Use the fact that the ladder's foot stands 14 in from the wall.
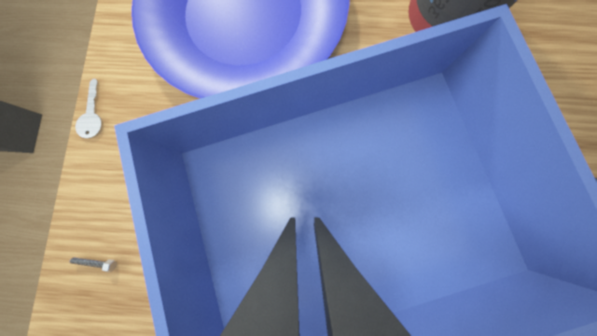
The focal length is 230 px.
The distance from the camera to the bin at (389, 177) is 7.1 in.
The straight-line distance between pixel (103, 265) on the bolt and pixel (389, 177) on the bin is 8.9 in.
